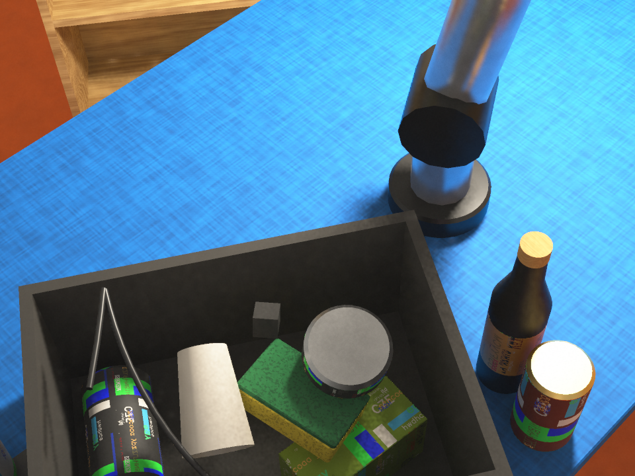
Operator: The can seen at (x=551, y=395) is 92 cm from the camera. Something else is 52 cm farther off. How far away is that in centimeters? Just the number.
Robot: 144
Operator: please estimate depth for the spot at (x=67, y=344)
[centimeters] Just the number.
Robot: 102.1
